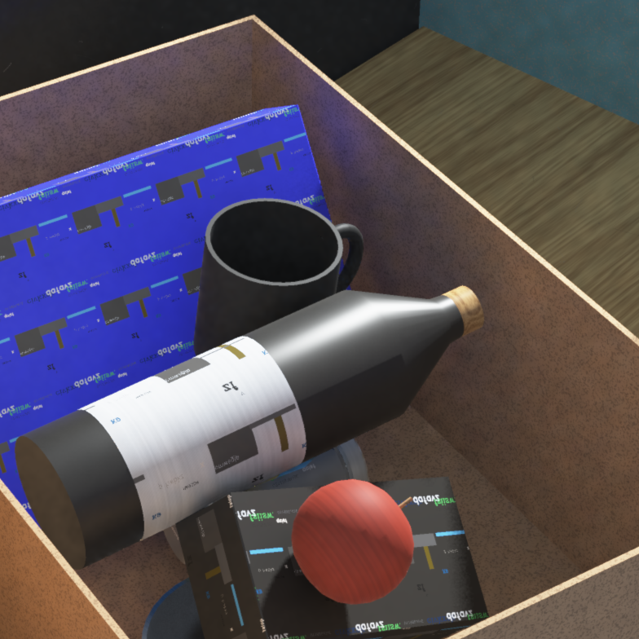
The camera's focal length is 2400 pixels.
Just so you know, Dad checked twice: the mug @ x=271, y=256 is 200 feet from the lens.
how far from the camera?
I think there's been a mix-up: it looks like 5.4 feet, not 200 feet.
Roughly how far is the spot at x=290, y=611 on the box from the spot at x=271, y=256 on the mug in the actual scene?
1 foot
